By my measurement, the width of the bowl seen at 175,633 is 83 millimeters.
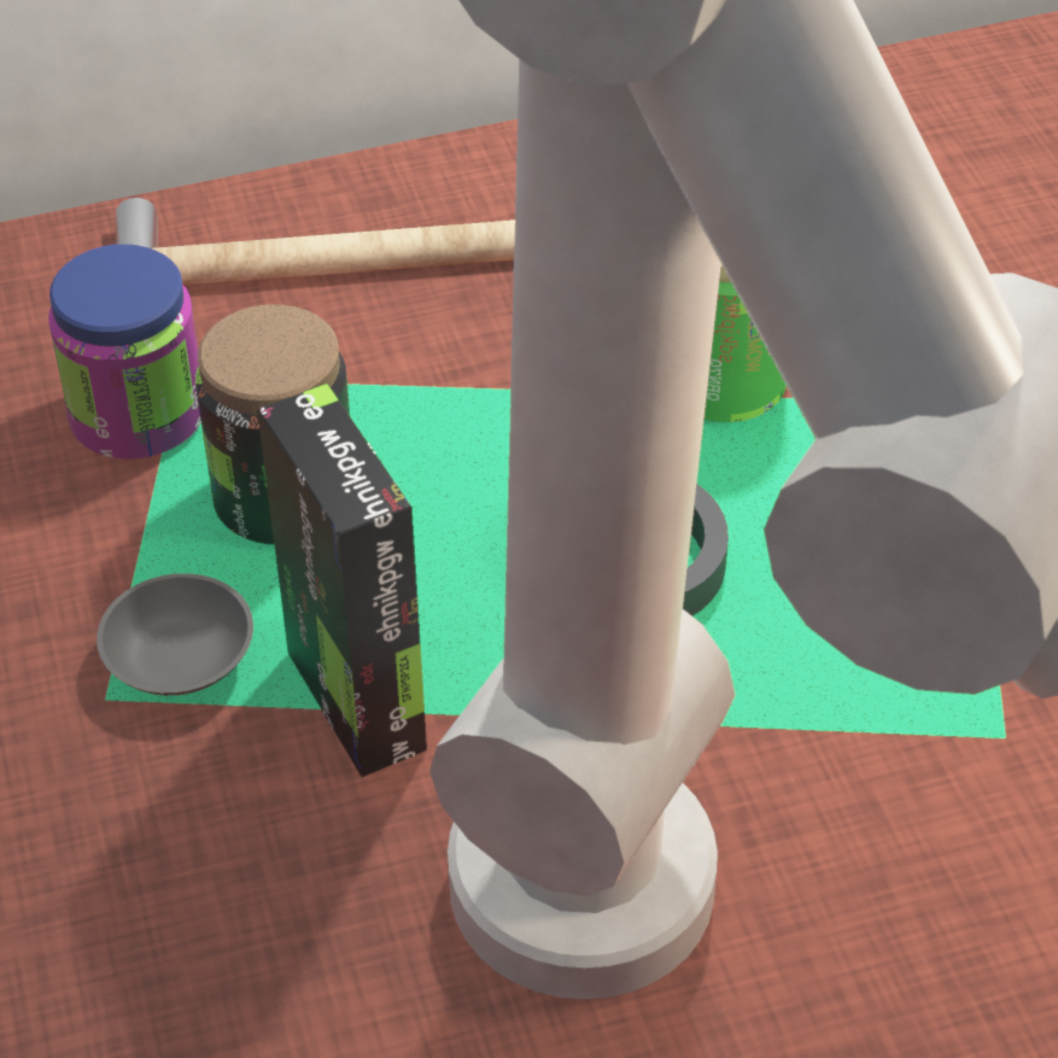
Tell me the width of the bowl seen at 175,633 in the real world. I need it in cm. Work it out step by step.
True size ≈ 8.3 cm, as given
Answer: 8.3 cm
